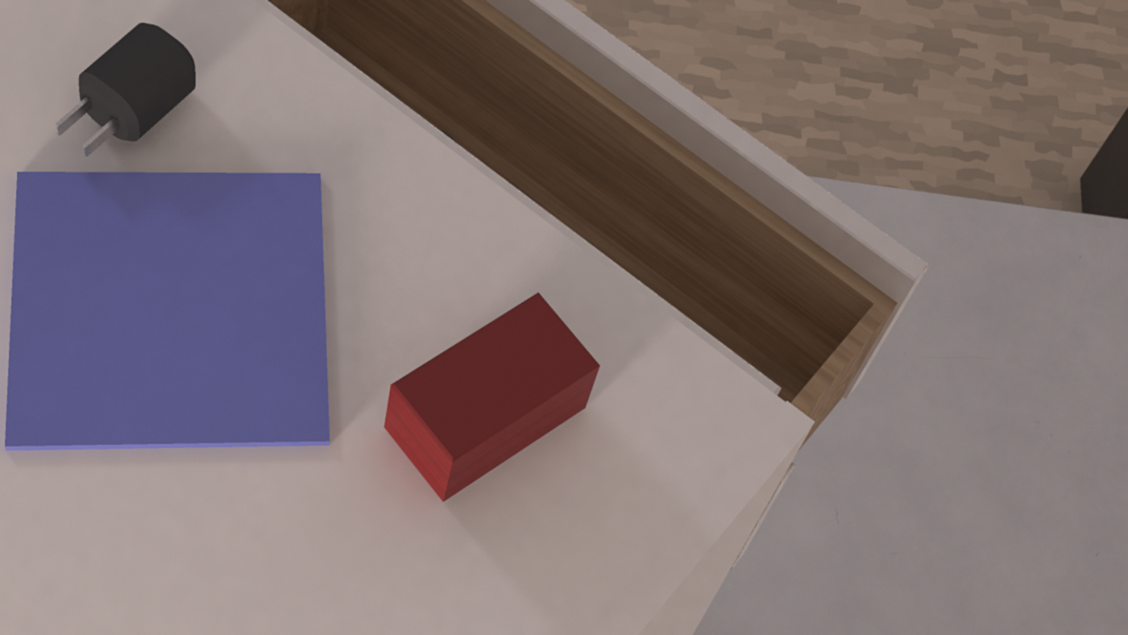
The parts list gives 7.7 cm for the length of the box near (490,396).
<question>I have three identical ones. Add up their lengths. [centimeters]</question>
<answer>23.1 cm</answer>
